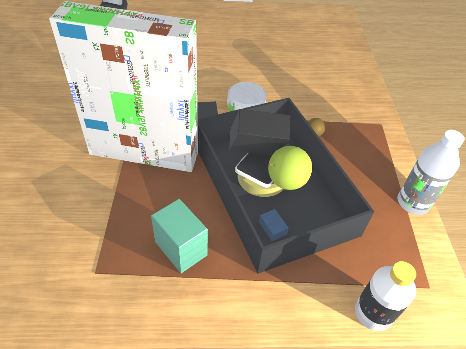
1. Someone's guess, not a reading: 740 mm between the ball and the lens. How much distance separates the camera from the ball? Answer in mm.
876 mm
